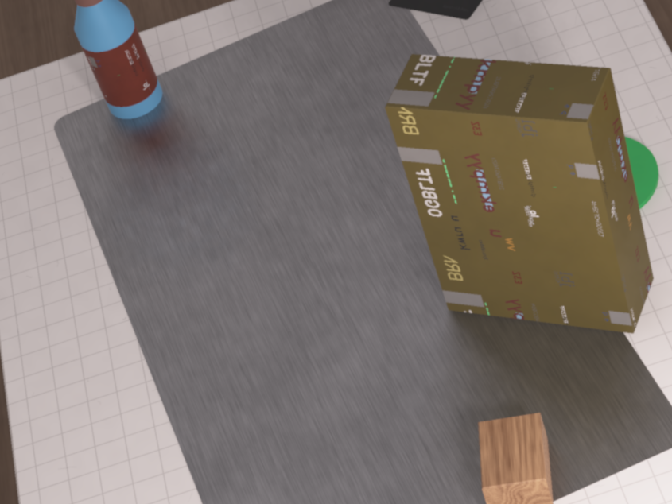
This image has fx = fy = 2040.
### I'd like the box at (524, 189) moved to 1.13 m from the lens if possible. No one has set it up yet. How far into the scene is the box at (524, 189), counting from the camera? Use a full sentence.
The scene depth at the box at (524, 189) is 1.46 m.

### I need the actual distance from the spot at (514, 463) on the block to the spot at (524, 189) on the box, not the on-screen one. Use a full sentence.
As the crow flies, the spot at (514, 463) on the block to the spot at (524, 189) on the box is 0.2 m.

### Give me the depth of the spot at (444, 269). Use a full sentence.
Seen from the camera, the spot at (444, 269) lies at a depth of 1.56 m.

